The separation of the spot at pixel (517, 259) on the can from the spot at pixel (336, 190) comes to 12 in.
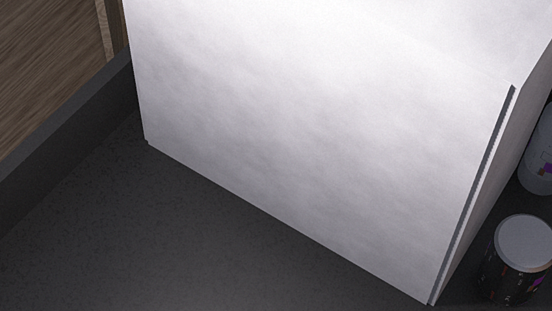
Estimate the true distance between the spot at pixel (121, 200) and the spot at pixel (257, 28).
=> 22.7 in
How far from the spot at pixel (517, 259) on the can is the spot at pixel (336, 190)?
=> 12 in
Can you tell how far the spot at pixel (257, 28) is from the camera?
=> 56.2 in
